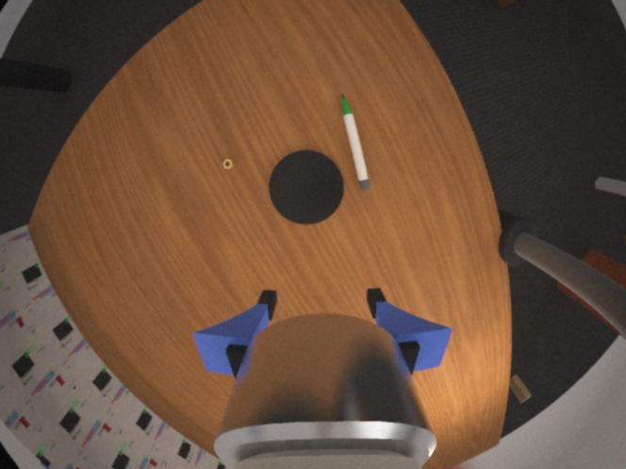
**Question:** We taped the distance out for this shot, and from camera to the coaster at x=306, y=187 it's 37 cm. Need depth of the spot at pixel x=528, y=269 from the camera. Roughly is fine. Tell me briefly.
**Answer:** The spot at pixel x=528, y=269 sits 123 cm from the camera.

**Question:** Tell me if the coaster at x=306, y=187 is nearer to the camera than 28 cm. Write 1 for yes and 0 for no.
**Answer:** 0

